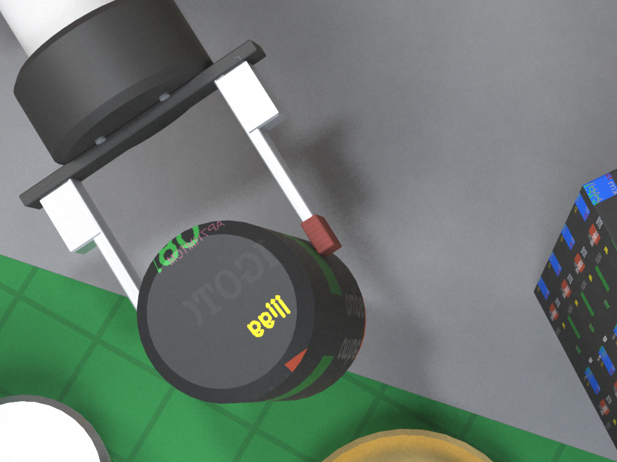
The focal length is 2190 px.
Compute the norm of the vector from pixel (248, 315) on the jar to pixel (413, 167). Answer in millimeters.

256 millimetres

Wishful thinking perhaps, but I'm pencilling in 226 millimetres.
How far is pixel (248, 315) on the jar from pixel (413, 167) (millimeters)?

256 millimetres

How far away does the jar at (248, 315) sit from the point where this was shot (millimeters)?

875 millimetres

